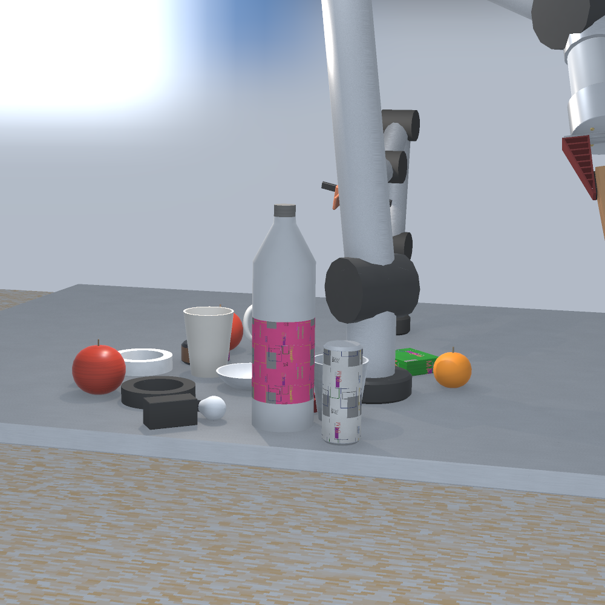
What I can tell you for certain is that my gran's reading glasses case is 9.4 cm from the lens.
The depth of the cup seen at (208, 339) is 184 cm.
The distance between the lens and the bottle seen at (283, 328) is 153 cm.
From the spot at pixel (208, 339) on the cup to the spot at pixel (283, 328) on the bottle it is 34 cm.
